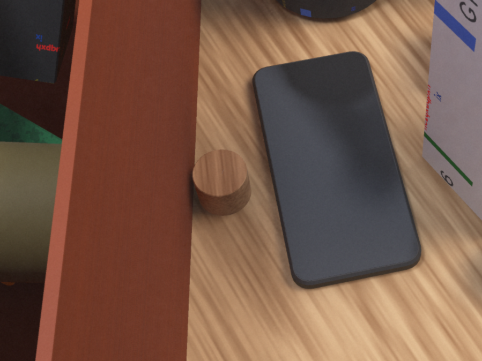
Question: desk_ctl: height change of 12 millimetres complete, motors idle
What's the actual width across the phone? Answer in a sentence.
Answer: The span of the phone from edge to edge is 71 millimetres.

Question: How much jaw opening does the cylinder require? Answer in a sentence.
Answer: The cylinder measures 30 millimetres across.

